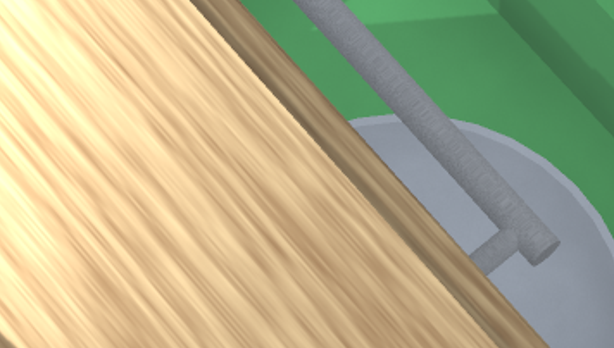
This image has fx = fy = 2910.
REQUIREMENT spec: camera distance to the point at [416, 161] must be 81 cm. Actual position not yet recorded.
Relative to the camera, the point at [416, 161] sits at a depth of 101 cm.
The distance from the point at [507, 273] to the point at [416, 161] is 5 cm.
